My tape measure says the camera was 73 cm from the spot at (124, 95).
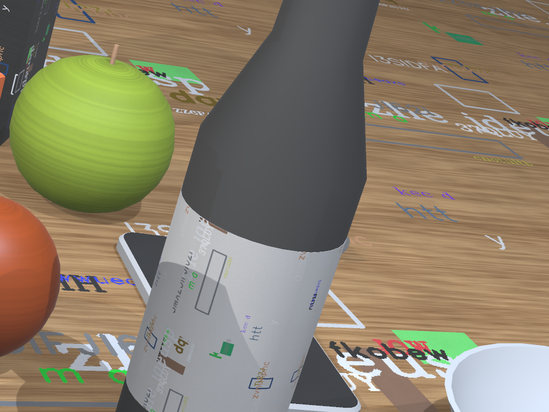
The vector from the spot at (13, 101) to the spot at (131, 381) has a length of 31.9 cm.
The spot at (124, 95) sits 73 cm from the camera.
